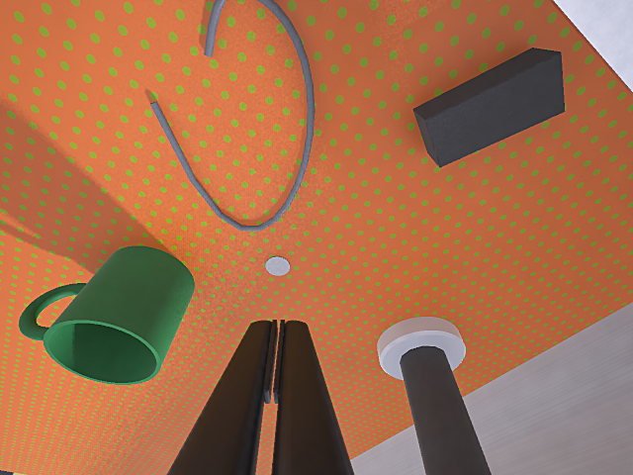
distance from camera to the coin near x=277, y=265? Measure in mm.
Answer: 275
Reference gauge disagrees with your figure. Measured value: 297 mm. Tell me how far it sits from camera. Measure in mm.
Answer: 297
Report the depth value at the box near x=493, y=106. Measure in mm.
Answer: 188
